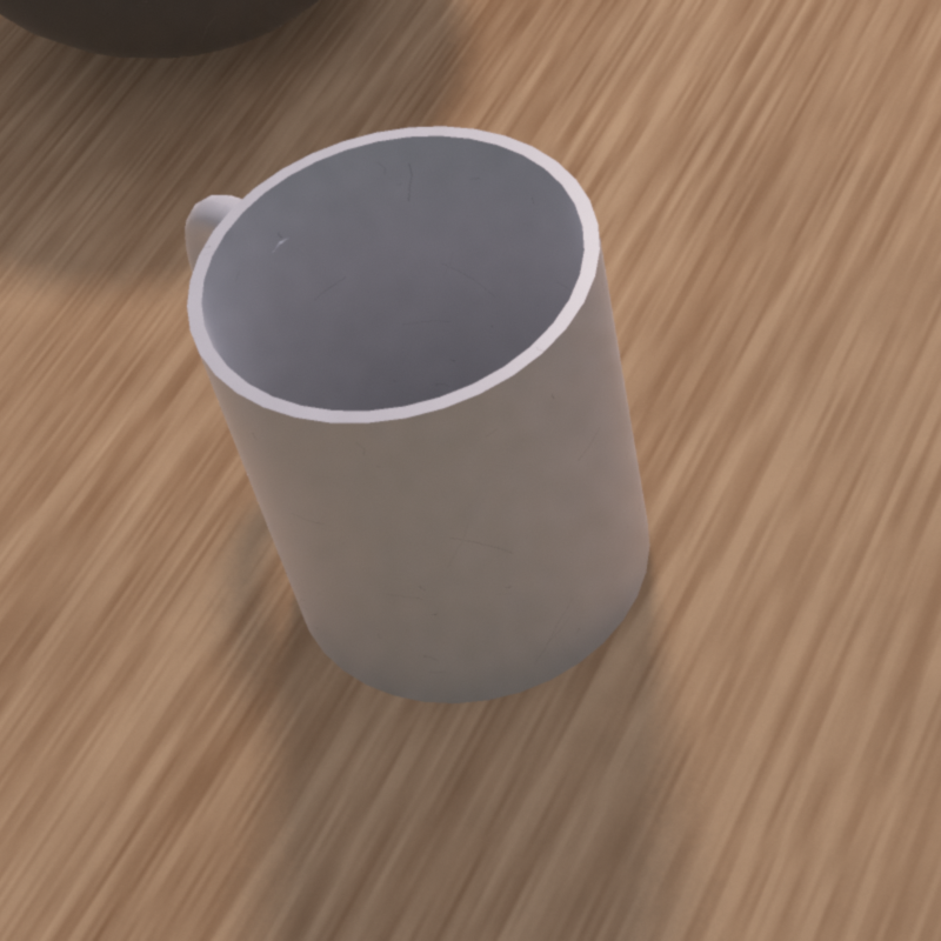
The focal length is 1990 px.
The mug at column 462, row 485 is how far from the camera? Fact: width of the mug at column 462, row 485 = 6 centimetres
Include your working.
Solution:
Actual span = 6.0 cm (from the question)
Edge pixels: (252, 487), (616, 343)
Span in the image = sqrt((616 - 252)^2 + (487 - 343)^2) = 391 px
Depth = focal length * actual span / span in the image = 1990 * 6.0 / 391 = 30.5 cm
